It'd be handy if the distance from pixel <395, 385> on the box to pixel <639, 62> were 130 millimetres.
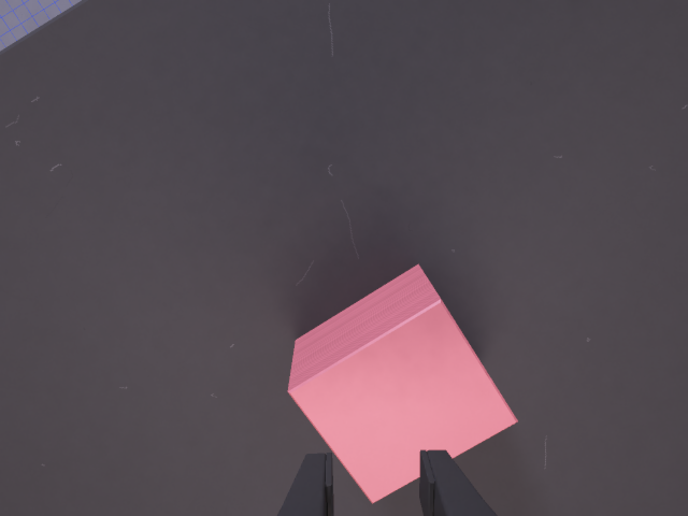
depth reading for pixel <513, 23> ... 211 millimetres
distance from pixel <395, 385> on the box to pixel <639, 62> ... 169 millimetres
